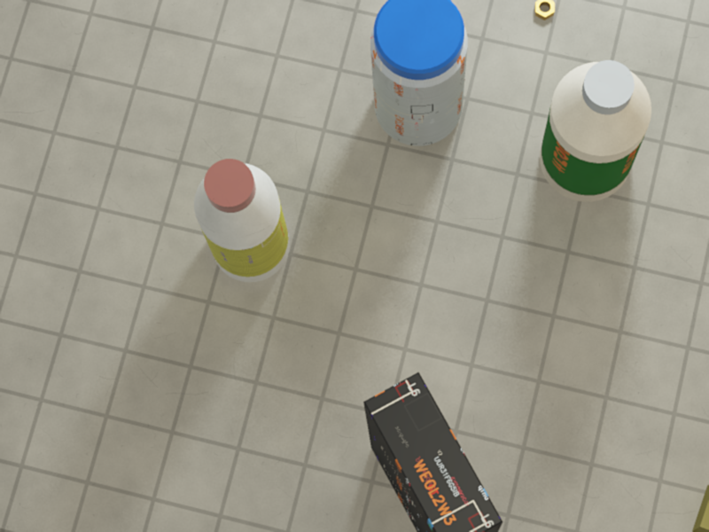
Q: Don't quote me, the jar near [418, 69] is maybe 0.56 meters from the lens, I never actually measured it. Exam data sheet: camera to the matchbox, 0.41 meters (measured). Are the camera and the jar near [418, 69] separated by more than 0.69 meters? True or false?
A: True.
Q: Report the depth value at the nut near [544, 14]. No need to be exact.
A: 1.18 meters.
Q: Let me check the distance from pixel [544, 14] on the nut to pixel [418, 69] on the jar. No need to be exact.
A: 0.18 meters.
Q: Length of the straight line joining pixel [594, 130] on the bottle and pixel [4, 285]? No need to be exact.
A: 0.41 meters.
